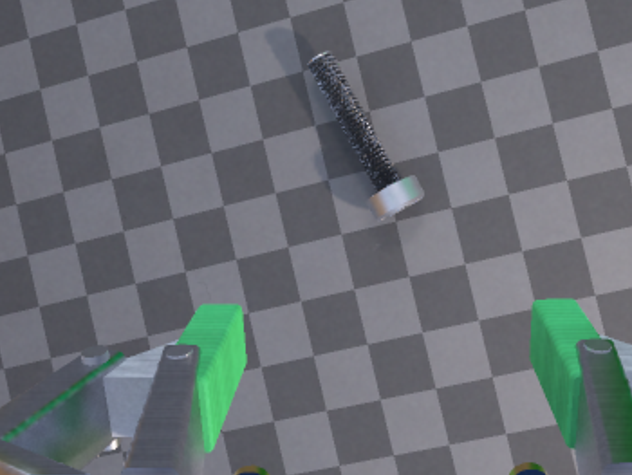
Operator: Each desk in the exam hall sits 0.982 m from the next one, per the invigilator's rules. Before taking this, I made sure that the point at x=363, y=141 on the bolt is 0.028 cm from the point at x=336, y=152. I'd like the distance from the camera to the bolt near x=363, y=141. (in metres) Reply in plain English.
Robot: Somewhere near 0.356 m.
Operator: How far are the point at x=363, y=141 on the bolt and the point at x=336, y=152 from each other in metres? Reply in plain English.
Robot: It looks closer to 0.028 m, so I'd double-check that 0.028 cm.
